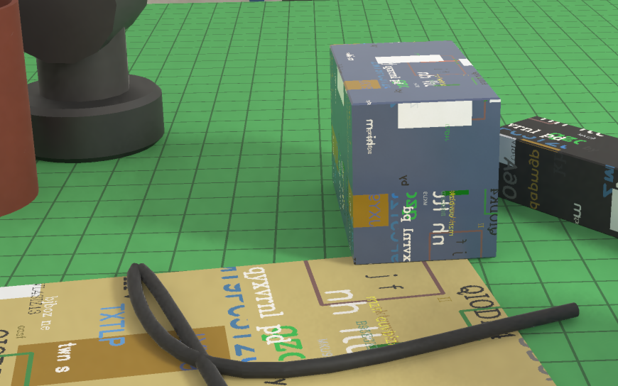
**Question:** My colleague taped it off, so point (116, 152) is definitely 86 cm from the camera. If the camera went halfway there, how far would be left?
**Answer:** That would be 43 cm.

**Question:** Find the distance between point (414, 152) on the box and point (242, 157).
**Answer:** 24.3 cm

